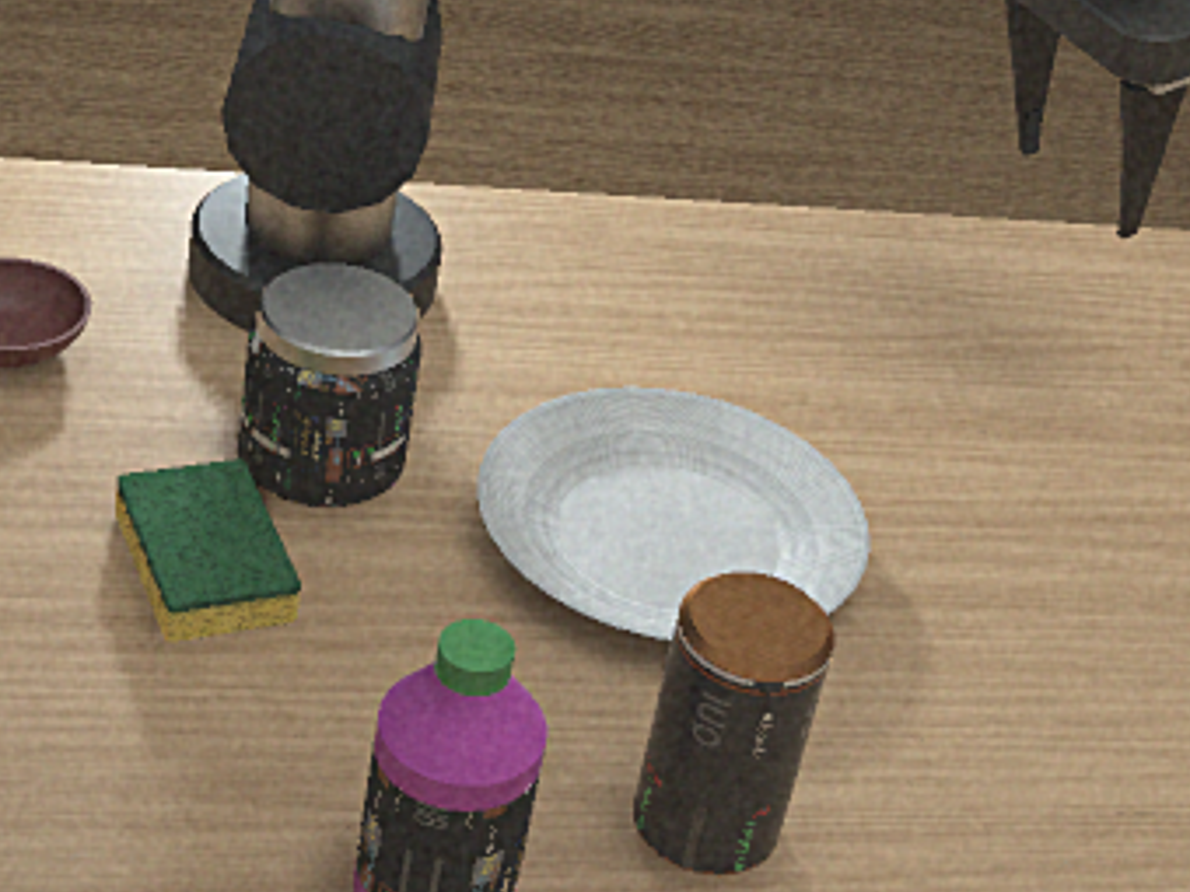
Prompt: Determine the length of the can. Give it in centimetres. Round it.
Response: About 13 cm

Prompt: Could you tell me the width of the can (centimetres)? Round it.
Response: About 6 cm

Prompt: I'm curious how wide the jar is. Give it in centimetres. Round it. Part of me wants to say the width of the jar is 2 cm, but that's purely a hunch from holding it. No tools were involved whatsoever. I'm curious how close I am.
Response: About 8 cm

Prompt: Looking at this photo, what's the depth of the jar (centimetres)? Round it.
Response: About 115 cm

